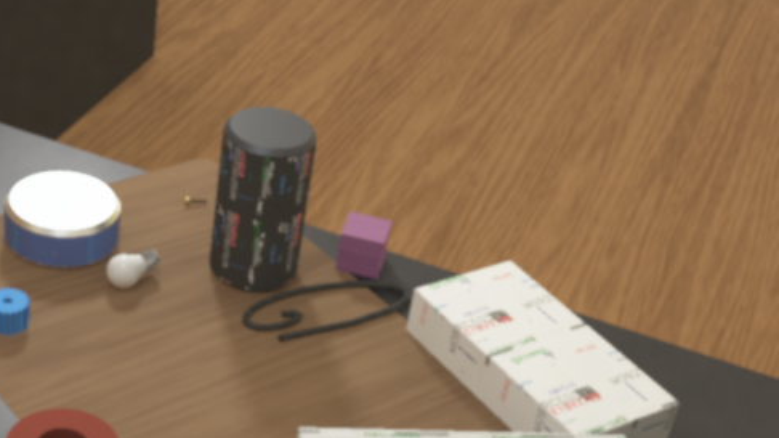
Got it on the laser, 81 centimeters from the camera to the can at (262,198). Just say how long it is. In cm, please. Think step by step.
Depth = 81.0 cm (given)
Edge pixels: (252, 291), (272, 108)
Apparent span = √((272 − 252)² + (291 − 108)²) = 184 px
Focal length ≈ 1540 px
True span = depth × apparent span / focal length = 81.0 × 184 / 1540 = 9.7 cm
